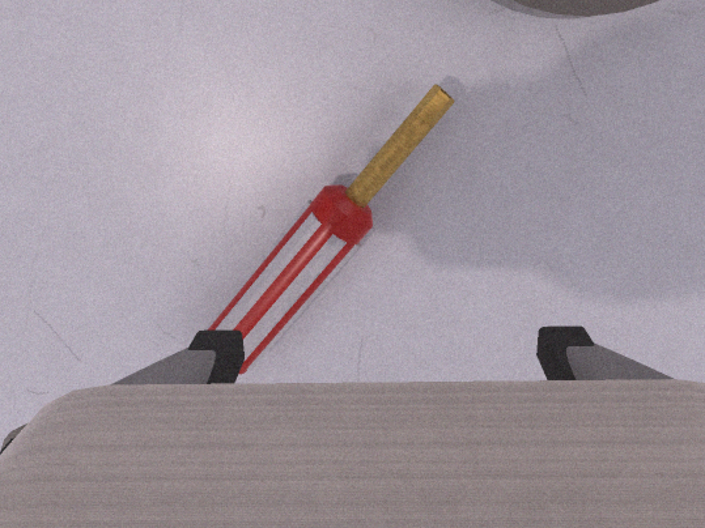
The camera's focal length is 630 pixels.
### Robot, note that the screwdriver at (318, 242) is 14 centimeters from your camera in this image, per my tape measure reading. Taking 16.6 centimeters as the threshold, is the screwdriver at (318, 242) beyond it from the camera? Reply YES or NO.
NO

